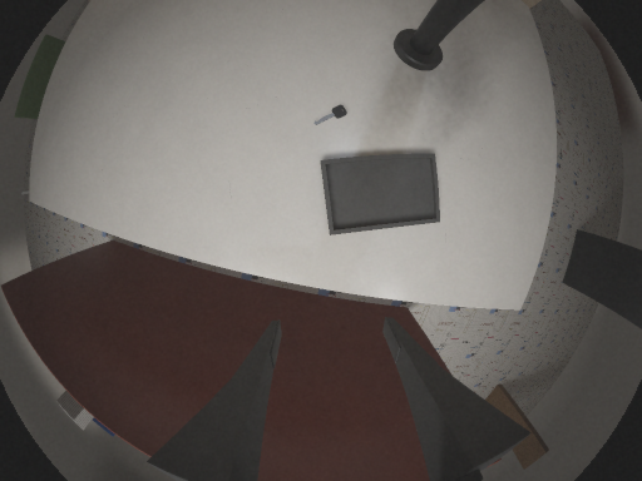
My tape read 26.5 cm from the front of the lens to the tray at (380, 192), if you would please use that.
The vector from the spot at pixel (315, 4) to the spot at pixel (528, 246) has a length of 56.8 cm.
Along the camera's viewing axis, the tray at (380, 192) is 26.5 cm out.
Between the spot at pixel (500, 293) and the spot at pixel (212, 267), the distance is 98.6 cm.
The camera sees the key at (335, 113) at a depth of 24.2 cm.
